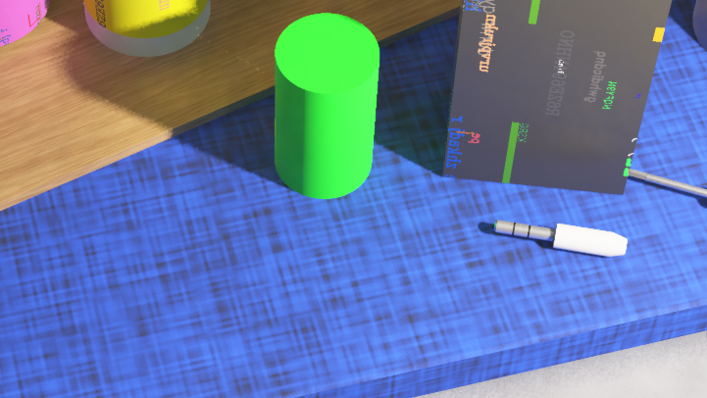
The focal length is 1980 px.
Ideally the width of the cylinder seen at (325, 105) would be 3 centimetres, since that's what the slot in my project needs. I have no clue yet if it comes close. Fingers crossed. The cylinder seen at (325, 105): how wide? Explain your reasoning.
Distance: about 95.0 cm
Edge pixels: (274, 104), (374, 108)
Size in the image = sqrt((374 - 274)^2 + (108 - 104)^2) = 100 px
Physical size = distance * size in the image / focal length = 95.0 * 100 / 1980 = 4.8 cm
